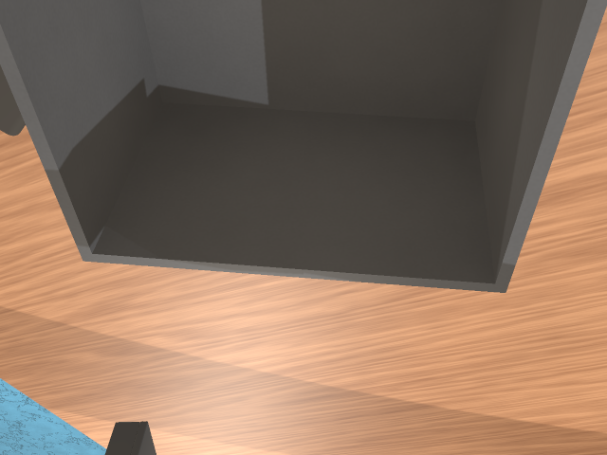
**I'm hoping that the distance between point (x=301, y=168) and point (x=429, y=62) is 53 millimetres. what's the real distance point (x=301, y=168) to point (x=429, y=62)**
approx. 48 millimetres

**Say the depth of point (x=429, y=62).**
approx. 179 millimetres

